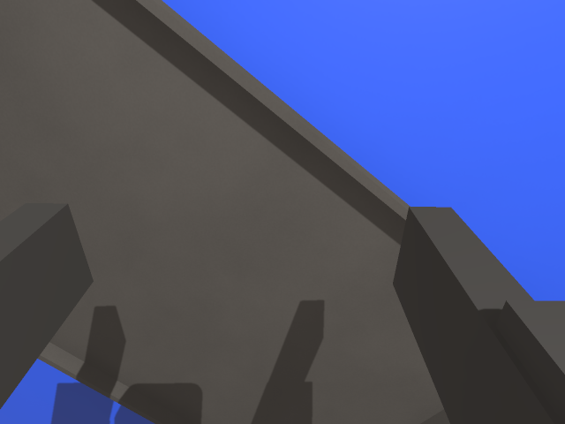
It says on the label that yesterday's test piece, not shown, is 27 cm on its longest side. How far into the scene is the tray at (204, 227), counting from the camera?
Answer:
14.4 cm
